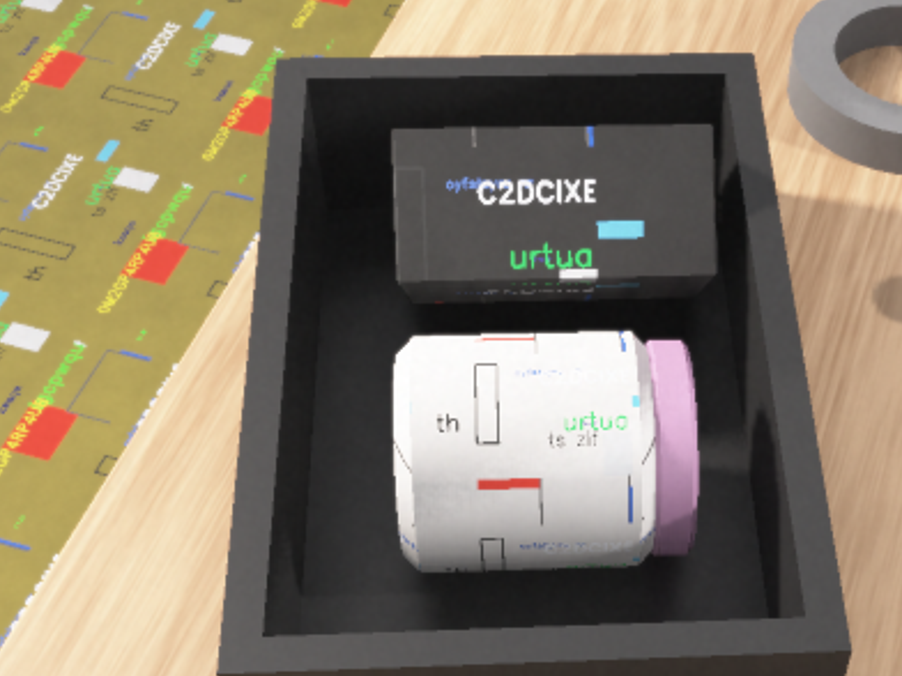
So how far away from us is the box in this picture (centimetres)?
Around 64.6 centimetres
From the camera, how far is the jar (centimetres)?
Around 57.7 centimetres
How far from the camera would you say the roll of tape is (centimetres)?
Around 76.8 centimetres
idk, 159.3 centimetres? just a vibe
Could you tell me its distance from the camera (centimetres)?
Around 76.8 centimetres
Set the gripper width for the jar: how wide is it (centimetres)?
Around 10.3 centimetres
